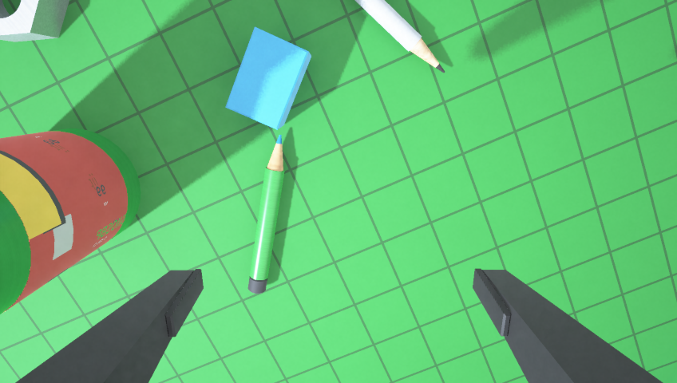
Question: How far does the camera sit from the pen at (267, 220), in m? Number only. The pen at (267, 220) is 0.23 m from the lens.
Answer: 0.23

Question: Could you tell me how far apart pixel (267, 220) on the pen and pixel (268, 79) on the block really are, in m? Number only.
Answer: 0.079

